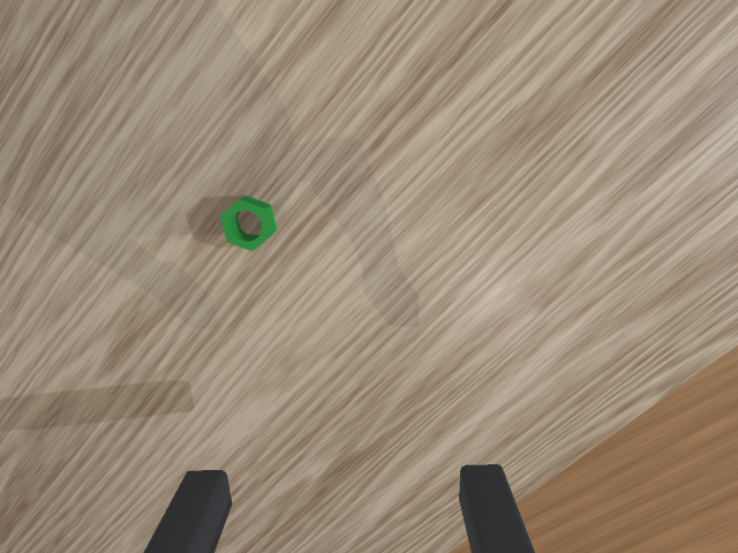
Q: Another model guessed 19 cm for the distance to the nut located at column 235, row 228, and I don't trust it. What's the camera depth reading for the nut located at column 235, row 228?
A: About 15.2 cm.
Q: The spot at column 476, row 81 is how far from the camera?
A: About 13.8 cm.
